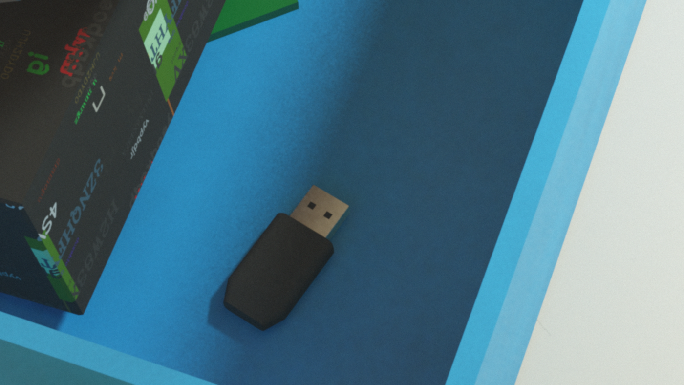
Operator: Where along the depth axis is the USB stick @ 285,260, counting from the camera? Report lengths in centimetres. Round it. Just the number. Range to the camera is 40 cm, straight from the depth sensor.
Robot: 40
